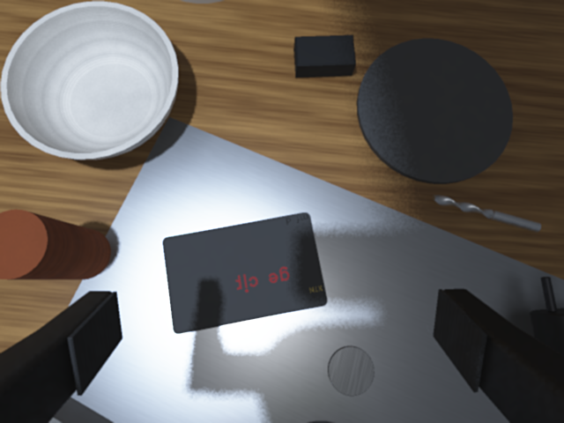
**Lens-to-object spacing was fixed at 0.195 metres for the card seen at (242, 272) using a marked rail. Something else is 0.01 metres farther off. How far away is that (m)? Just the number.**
0.205

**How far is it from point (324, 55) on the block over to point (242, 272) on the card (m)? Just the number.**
0.137

